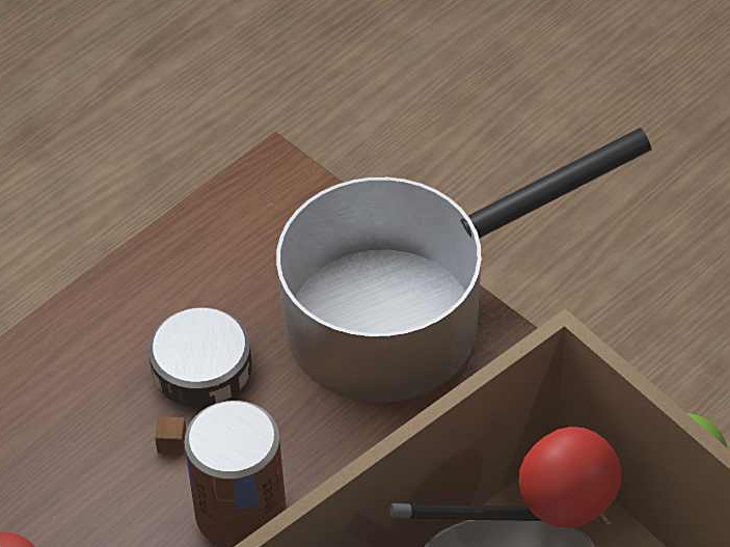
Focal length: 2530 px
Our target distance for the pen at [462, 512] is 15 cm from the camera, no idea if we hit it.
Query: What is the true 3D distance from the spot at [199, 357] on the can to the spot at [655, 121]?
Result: roughly 119 cm
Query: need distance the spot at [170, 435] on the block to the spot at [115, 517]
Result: roughly 8 cm
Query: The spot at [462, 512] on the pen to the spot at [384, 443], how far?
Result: roughly 8 cm
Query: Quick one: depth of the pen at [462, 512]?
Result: roughly 190 cm
